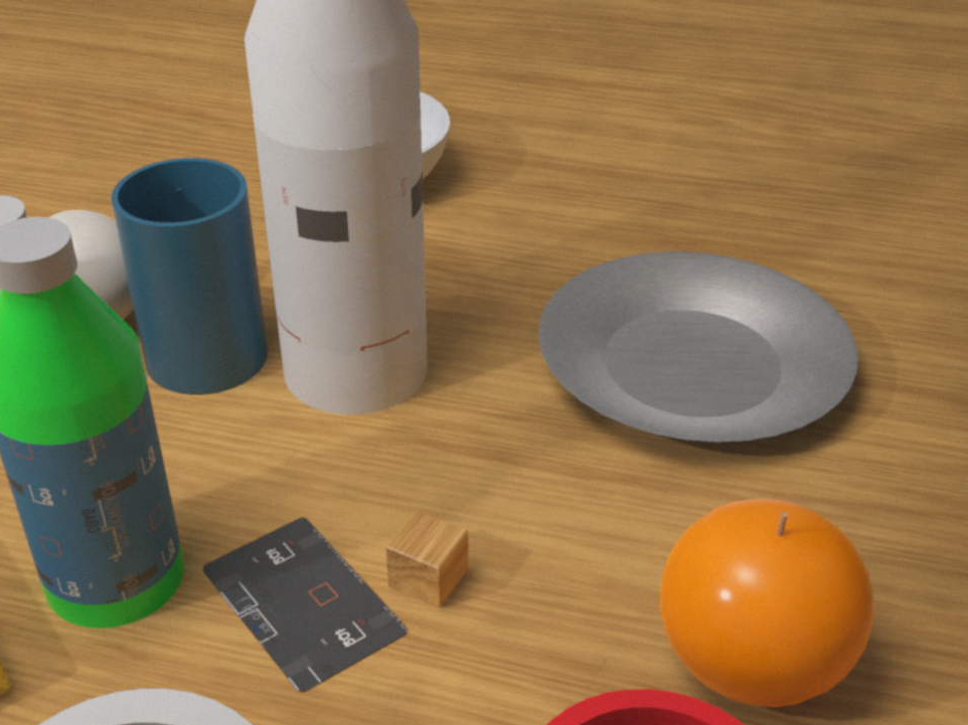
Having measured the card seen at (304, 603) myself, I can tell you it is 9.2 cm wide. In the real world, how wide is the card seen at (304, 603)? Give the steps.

Real size = 9.2 cm (given)
So the width is 9.2 cm.
